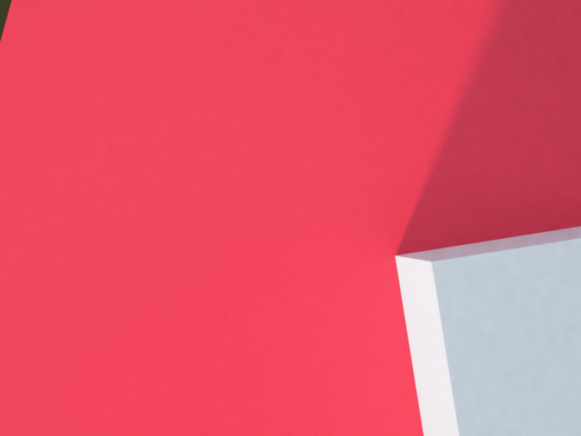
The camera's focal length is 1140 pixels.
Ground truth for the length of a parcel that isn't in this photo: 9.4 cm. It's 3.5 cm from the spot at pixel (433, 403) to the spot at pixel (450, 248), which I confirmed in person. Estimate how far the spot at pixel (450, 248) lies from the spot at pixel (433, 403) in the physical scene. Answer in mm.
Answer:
35 mm.
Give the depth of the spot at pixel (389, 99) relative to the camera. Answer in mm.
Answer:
236 mm.
